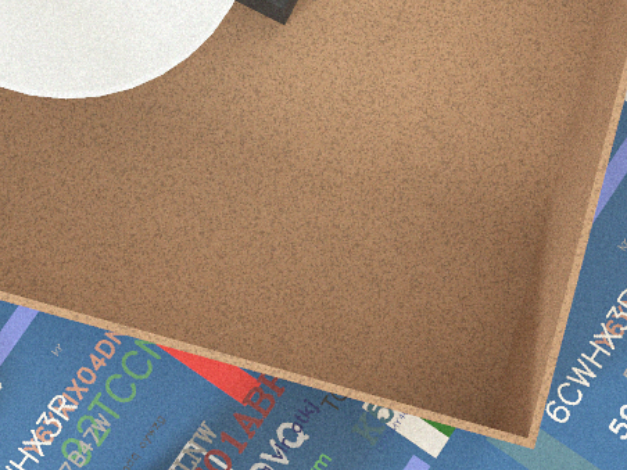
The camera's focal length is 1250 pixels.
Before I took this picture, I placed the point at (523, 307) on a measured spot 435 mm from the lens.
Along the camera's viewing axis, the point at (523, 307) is 435 mm out.
